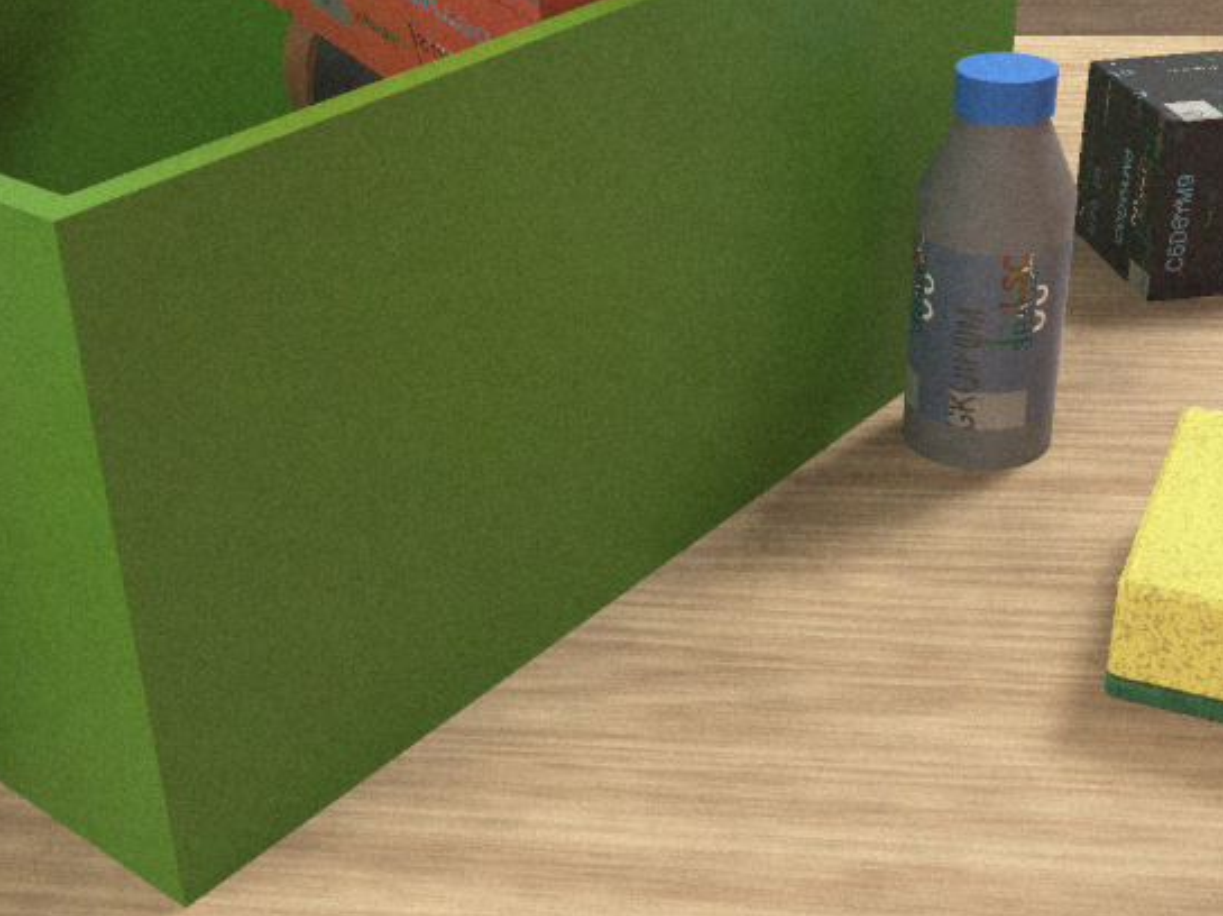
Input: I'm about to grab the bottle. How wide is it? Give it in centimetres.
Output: 4.7 cm
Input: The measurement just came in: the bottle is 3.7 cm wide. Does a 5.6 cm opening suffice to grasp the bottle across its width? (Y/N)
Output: Y
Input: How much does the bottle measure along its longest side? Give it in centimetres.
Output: 10.2 cm
